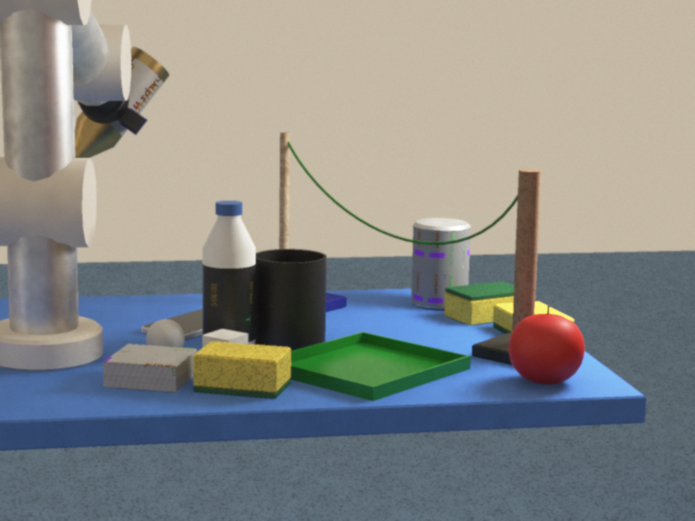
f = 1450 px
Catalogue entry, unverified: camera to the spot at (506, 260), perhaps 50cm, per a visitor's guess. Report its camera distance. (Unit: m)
Approx. 6.31 m.
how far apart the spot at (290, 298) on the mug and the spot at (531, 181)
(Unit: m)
Approx. 0.3 m.
